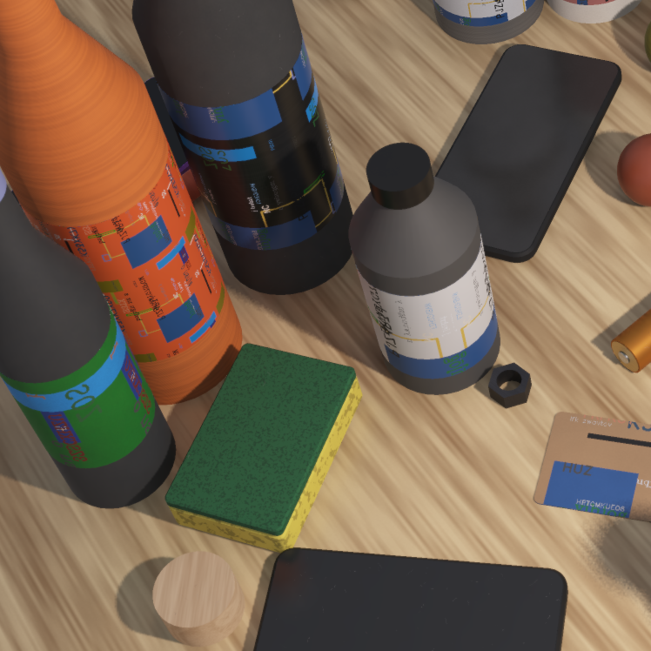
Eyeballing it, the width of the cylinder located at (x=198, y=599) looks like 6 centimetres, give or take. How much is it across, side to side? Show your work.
Distance ~ 78.1 cm
Endpoints: (161, 618), (236, 579)
Span in pixels = sqrt((236 - 161)**2 + (618 - 579)**2) = 85 px
Focal length ~ 1650 px
Actual span = distance * span in pixels / focal length = 78.1 * 85 / 1650 = 4.0 cm
